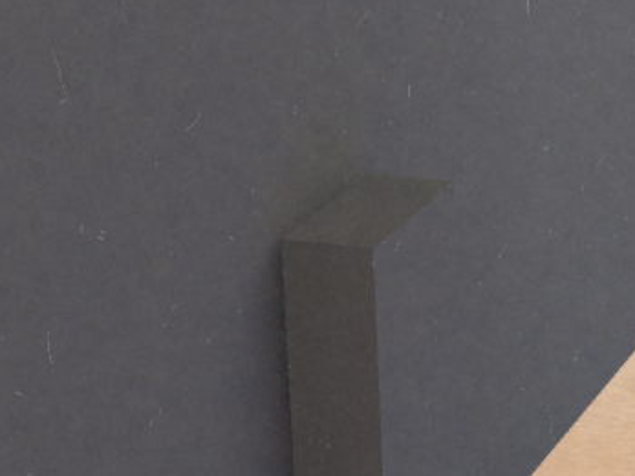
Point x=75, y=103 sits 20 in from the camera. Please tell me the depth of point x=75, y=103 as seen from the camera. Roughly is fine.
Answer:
20 in
